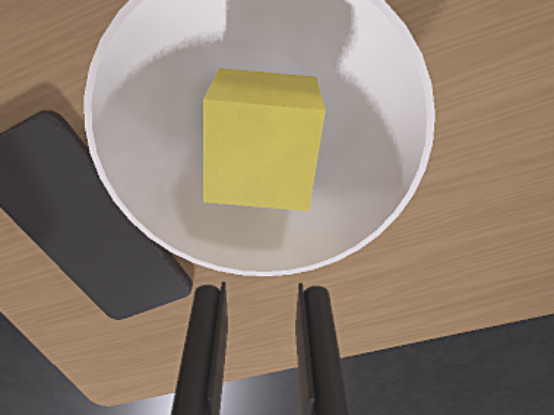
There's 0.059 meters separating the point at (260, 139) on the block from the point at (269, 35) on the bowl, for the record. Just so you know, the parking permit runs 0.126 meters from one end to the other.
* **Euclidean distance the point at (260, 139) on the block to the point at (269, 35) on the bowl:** 0.059 meters.
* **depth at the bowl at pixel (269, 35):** 0.189 meters.
